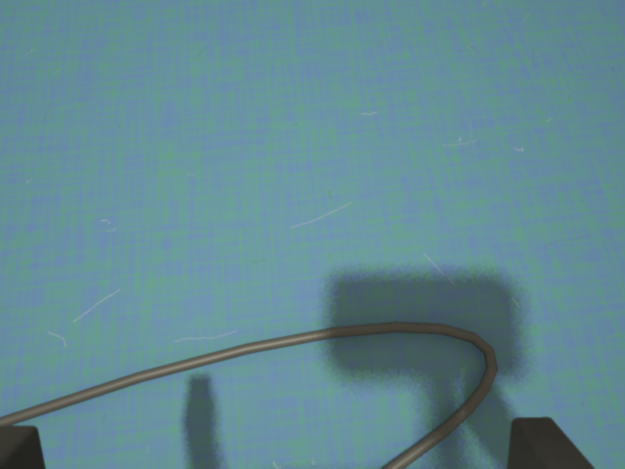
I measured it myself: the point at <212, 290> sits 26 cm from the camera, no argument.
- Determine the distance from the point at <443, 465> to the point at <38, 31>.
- It comes to 43.5 cm.
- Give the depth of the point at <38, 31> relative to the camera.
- That's 33.7 cm.
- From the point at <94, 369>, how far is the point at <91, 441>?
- 3.9 cm
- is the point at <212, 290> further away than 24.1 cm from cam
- yep
